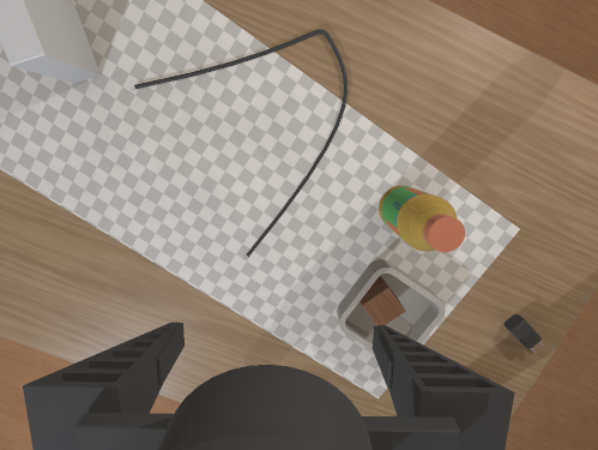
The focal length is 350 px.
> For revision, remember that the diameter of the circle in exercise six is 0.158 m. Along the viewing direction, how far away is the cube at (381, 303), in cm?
around 40.2 cm
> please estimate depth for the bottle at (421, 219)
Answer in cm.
around 30.6 cm
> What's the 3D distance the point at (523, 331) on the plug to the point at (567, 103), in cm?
around 27.1 cm
